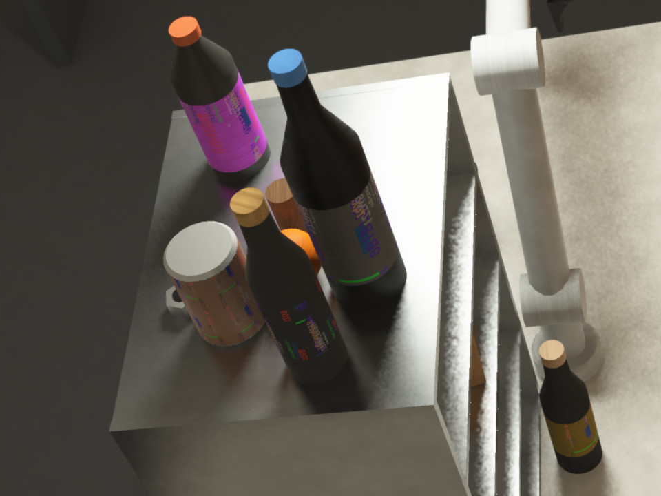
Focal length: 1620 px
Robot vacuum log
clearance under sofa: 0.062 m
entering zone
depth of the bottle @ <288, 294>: 1.44 m
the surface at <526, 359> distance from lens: 2.13 m
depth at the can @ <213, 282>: 1.52 m
